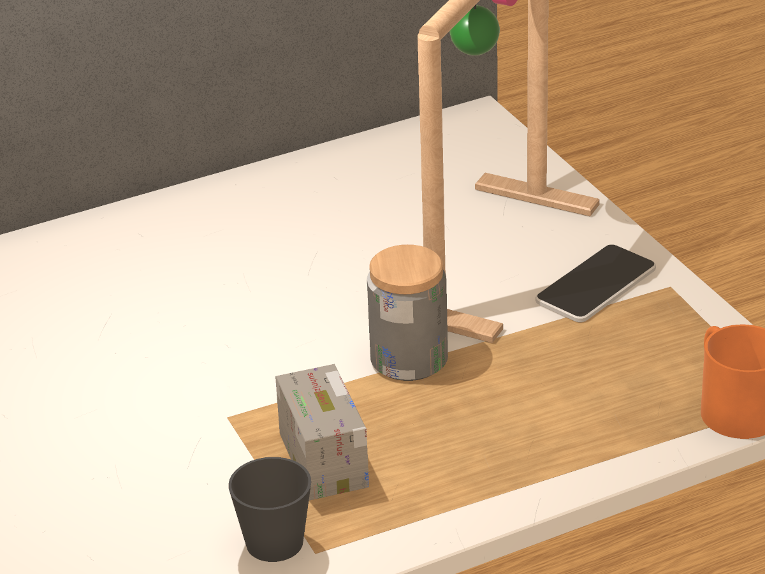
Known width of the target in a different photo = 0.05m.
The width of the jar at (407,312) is 0.09m.
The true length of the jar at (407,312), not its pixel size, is 0.15m.
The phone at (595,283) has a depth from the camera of 2.63m.
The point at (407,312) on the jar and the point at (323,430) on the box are 0.21m apart.
